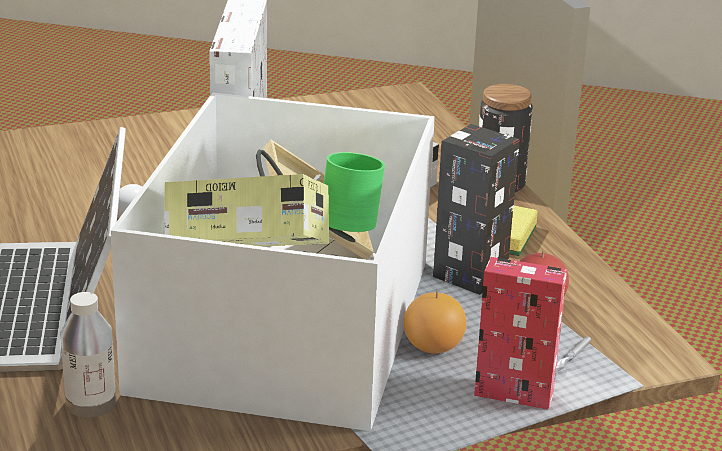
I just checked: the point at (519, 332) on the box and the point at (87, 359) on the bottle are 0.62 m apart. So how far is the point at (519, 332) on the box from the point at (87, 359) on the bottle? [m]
0.62 m
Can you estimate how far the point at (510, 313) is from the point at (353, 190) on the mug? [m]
I get 0.3 m.
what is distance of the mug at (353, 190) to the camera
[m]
It's 2.2 m away.
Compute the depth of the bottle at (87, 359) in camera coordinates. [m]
Depth: 2.09 m.
